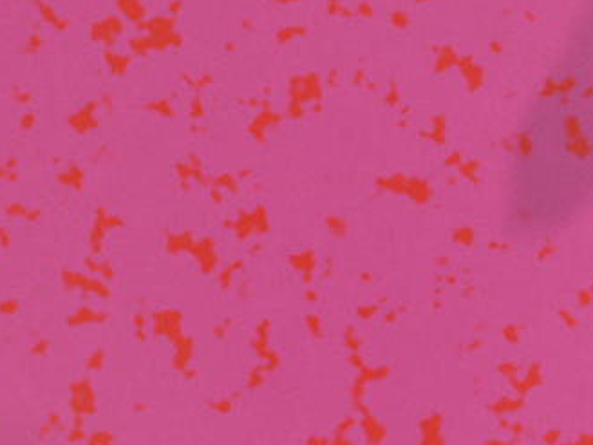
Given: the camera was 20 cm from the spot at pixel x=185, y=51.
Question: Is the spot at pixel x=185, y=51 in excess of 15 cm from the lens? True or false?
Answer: true

